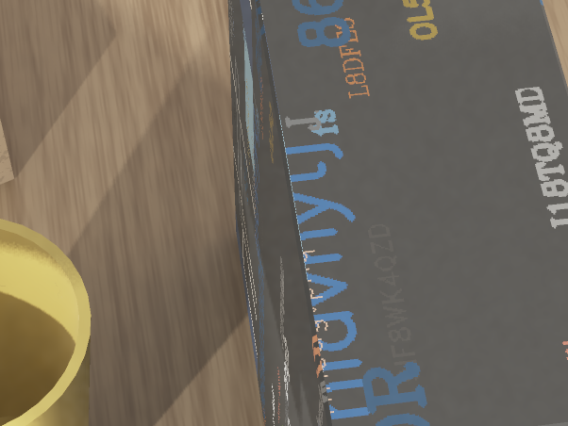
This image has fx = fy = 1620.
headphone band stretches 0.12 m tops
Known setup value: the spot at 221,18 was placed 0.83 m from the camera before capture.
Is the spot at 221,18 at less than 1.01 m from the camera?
Yes

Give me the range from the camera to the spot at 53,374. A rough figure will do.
Around 0.66 m

